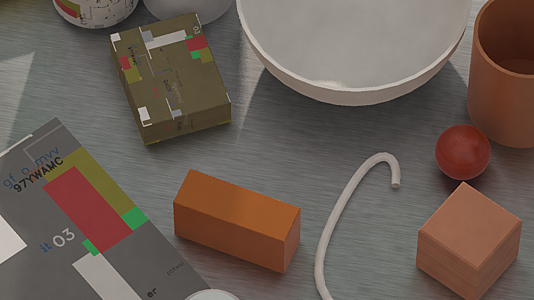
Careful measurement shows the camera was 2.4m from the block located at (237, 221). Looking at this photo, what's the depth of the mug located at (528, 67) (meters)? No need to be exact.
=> The camera is 2.5m from the mug located at (528, 67).
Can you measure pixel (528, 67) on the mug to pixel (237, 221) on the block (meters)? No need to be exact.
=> Straight line: 0.3m.
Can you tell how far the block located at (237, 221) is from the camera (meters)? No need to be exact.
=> That's 2.4m.
